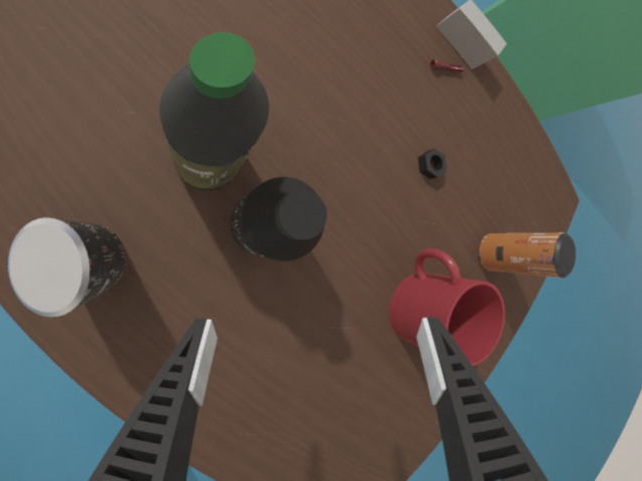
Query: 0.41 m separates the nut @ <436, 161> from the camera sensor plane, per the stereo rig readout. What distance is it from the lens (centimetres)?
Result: The camera is 41 cm from the nut @ <436, 161>.
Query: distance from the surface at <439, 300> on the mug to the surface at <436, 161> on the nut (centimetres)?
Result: 18.4 cm
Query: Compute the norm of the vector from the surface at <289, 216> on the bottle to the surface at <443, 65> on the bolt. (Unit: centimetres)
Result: I get 36.4 cm.
